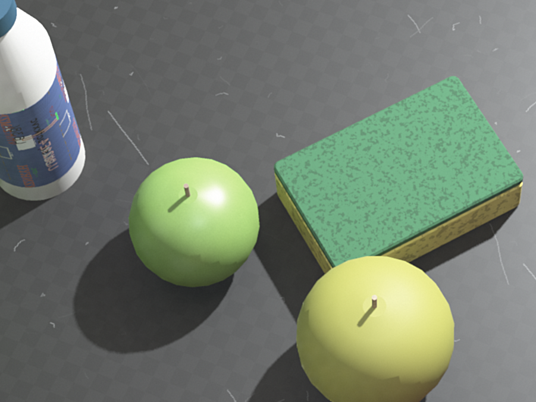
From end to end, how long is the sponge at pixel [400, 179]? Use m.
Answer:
0.113 metres
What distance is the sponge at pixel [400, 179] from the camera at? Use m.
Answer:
0.938 metres
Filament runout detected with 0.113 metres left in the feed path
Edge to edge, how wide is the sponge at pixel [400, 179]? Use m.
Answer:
0.077 metres
